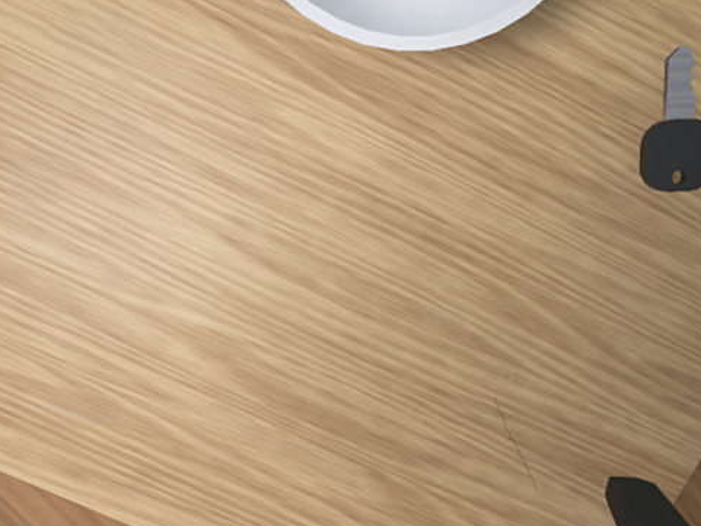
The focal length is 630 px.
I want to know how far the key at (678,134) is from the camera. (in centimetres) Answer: 16.9 cm
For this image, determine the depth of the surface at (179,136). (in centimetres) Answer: 17.2 cm
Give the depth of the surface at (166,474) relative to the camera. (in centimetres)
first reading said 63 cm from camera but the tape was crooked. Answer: 18.8 cm
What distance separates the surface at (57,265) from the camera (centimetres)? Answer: 17.7 cm
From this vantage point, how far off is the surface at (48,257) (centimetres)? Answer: 17.7 cm
